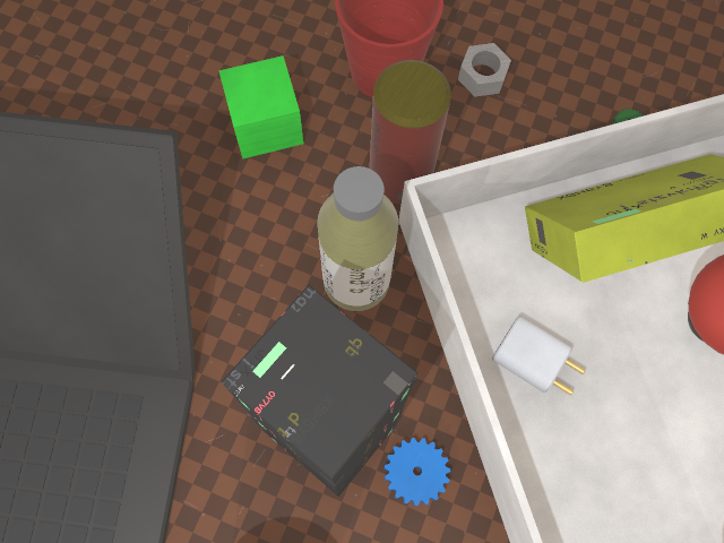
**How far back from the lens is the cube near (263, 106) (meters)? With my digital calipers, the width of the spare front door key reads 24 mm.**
0.599 metres.

